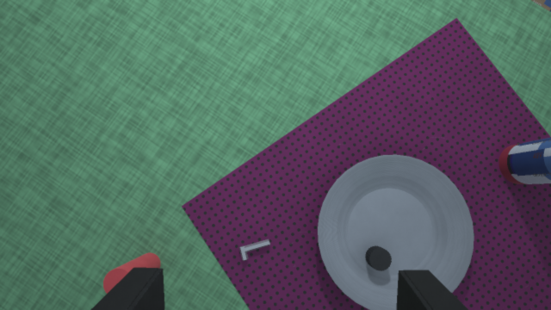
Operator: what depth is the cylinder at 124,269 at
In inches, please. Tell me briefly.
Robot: Roughly 12.8 inches from the viewpoint.
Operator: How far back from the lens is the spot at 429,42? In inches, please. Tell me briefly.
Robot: The depth is 17.6 inches.
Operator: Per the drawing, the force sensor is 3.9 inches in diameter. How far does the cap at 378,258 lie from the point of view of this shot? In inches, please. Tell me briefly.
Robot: The depth is 15.4 inches.
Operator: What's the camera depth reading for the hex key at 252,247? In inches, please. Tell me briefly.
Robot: 15.9 inches.
